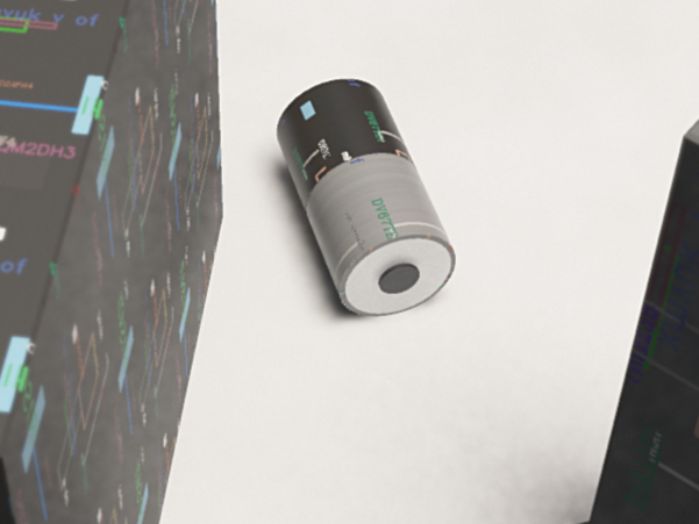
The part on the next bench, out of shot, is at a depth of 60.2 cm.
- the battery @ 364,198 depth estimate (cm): 48.9
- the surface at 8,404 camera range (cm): 28.2
